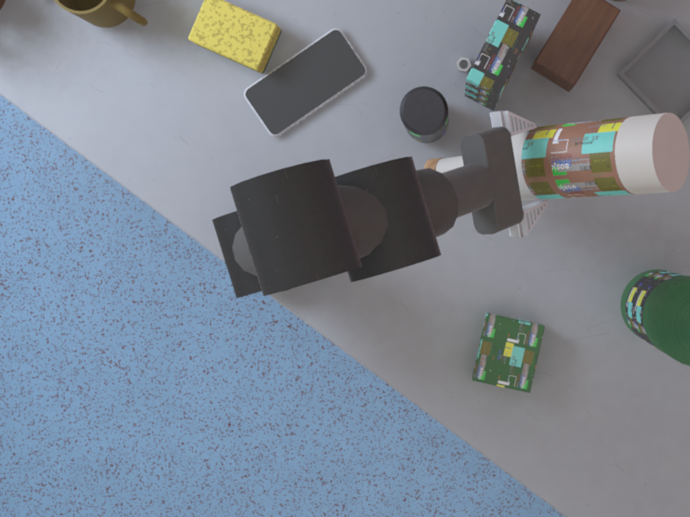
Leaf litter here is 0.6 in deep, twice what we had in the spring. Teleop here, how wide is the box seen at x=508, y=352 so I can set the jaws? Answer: Roughly 2.8 in
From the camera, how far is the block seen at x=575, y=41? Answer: Roughly 49.1 in
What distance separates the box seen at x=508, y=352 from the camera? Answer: Roughly 51.4 in
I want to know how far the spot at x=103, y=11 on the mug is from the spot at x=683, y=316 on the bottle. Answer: Roughly 28.7 in
